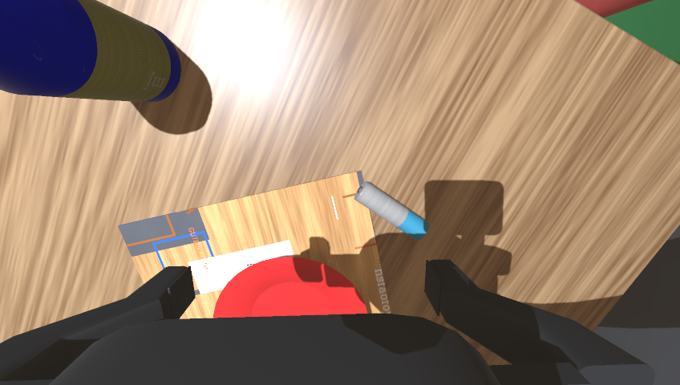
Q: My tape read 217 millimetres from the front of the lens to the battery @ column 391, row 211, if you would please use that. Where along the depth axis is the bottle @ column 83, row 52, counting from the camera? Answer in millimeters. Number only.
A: 127
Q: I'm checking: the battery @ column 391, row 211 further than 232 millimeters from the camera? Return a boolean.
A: False
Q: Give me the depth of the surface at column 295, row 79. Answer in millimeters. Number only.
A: 210
